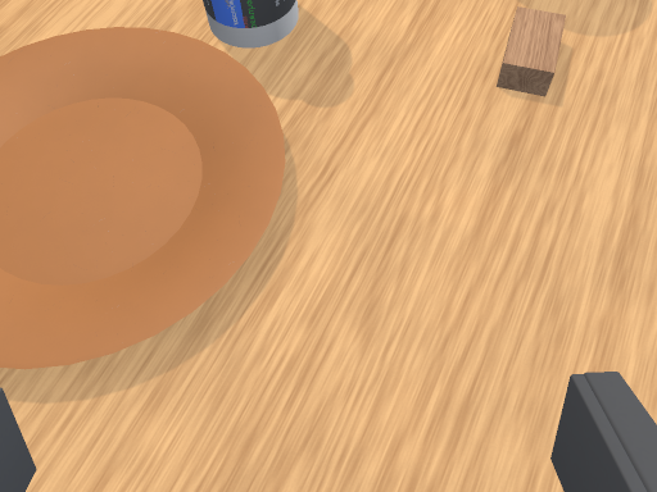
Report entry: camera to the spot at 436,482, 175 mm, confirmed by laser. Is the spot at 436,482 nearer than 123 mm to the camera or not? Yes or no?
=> no
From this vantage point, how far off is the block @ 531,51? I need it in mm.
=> 244 mm
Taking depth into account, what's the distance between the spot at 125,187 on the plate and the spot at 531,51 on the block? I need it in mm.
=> 176 mm
